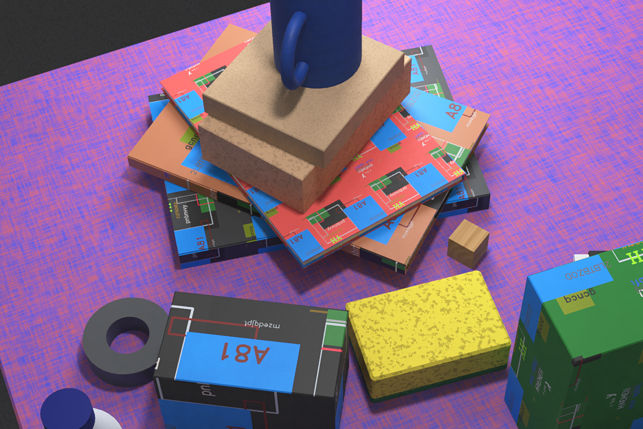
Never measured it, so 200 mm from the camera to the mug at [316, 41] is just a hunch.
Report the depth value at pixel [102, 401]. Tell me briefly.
919 mm.
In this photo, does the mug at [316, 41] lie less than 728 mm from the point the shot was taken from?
nope
